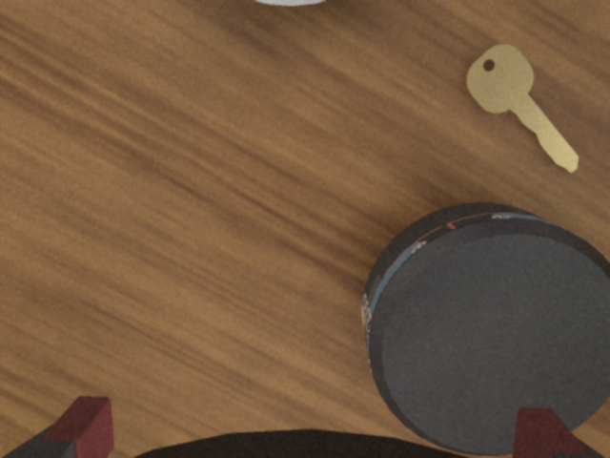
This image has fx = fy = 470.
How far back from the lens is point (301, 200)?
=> 6.9 inches
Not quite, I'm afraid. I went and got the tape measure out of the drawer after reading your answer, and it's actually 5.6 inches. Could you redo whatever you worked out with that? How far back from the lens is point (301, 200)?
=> 5.6 inches
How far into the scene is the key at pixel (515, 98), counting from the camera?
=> 5.2 inches
